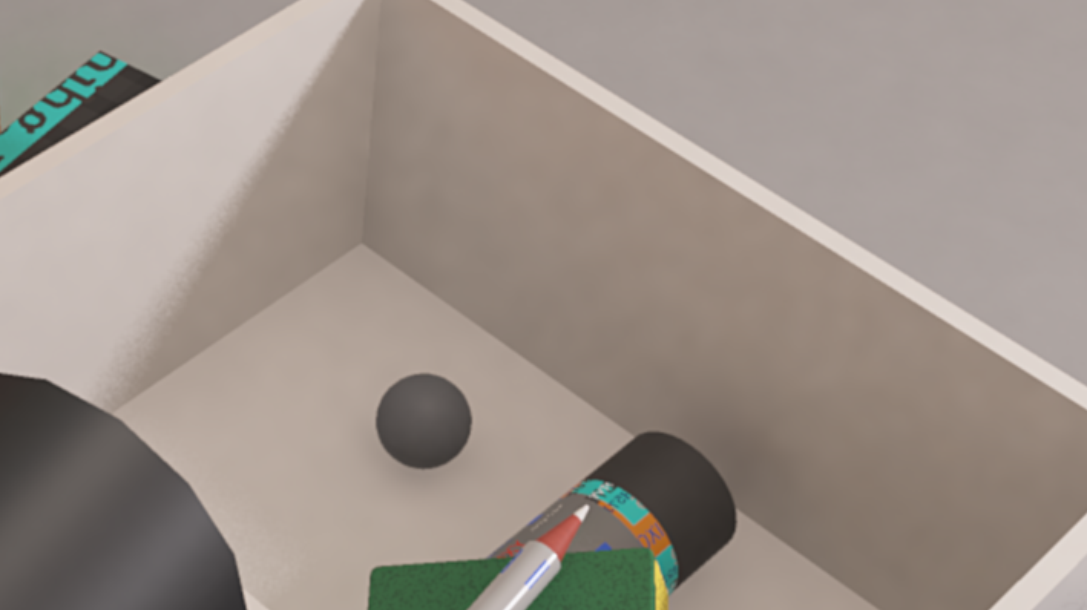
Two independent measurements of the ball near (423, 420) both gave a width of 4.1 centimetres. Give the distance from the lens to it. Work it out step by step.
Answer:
Actual span = 4.1 cm (your figure)
Edge pixels: (376, 421), (471, 421)
Span in the image = 471 - 376 = 95 px
Focal length ≈ 2250 px
Depth = focal length * actual span / span in the image = 2250 * 4.1 / 95 = 97.1 cm
